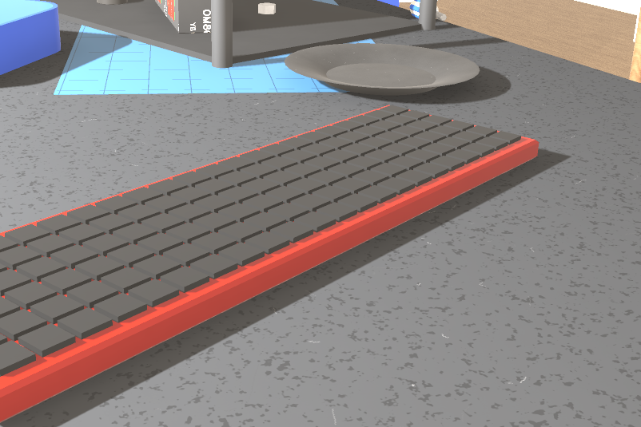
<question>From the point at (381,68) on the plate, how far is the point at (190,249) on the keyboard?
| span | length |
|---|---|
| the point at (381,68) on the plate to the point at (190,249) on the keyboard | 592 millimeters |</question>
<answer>592 millimeters</answer>
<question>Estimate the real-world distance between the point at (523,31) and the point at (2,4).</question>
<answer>6371 millimeters</answer>
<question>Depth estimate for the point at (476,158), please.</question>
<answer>782 millimeters</answer>
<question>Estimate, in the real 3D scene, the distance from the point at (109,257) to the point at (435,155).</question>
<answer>307 millimeters</answer>
